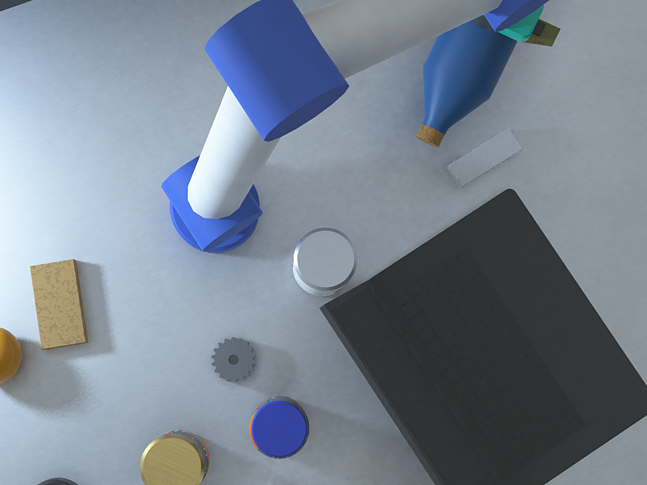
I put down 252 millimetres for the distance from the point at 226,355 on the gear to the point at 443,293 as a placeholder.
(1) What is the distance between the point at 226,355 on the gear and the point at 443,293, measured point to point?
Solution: About 278 millimetres apart.
